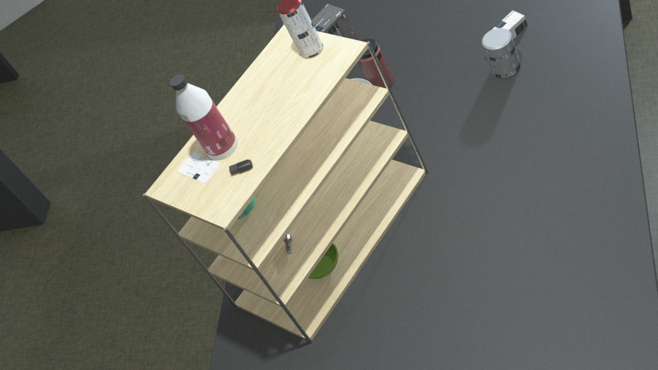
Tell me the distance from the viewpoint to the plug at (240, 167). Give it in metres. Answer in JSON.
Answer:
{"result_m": 1.87}
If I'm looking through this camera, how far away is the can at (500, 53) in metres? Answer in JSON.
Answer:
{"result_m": 2.34}
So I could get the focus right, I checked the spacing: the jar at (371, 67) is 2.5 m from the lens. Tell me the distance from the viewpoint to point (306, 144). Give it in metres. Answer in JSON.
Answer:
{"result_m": 2.11}
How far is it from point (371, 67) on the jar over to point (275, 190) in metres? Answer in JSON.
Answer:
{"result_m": 0.59}
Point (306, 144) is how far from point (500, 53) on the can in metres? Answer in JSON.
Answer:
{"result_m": 0.59}
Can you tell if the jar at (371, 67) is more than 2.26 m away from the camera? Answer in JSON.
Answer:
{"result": true}
